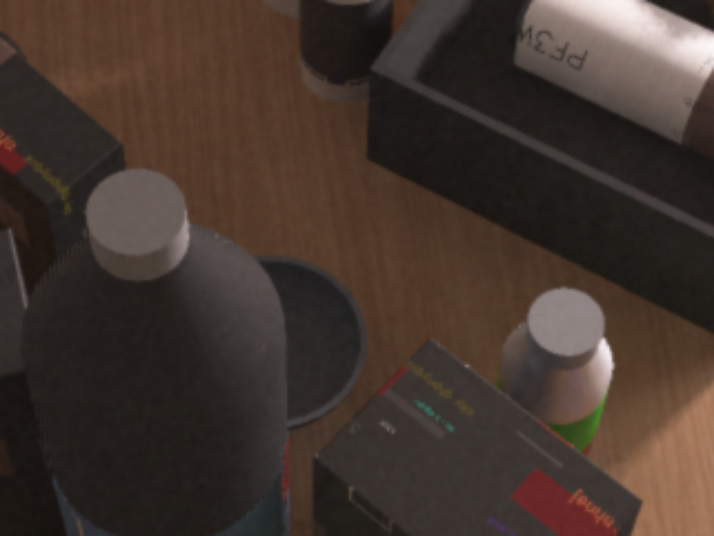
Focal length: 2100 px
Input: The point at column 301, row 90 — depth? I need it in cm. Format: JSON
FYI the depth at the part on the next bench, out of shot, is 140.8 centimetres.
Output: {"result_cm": 102.5}
